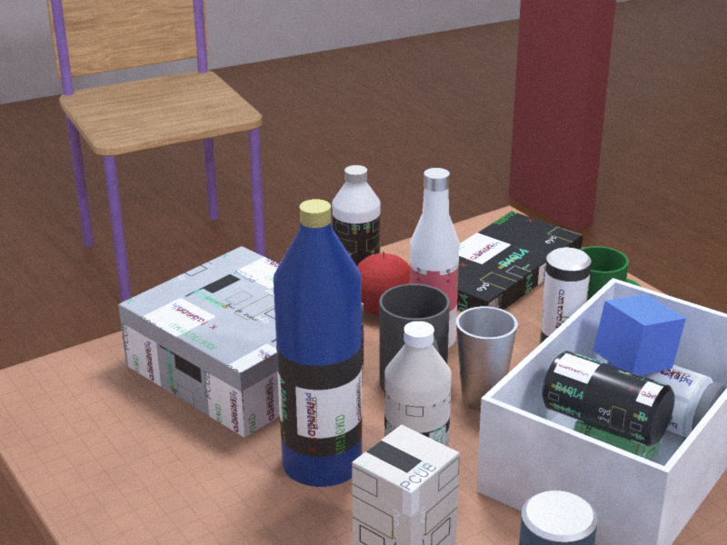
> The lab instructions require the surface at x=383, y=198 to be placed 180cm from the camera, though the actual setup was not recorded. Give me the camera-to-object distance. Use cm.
Approx. 364.5cm.
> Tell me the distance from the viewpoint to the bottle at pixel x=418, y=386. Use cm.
Approx. 119.3cm.
